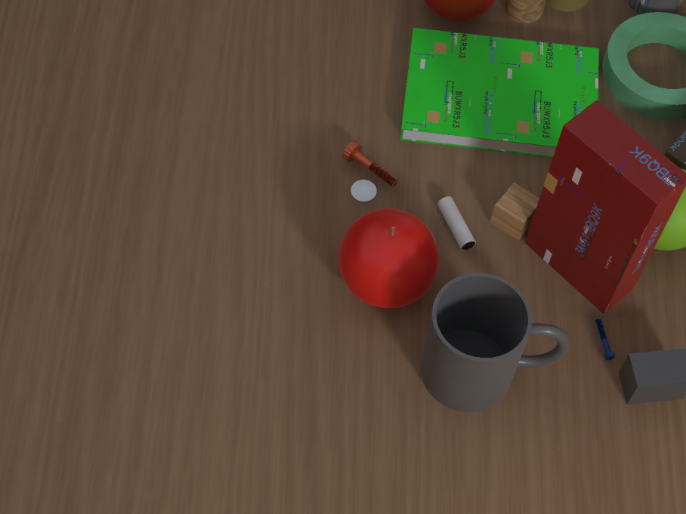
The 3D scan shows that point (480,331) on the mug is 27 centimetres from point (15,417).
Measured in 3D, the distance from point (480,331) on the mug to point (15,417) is 27 centimetres.
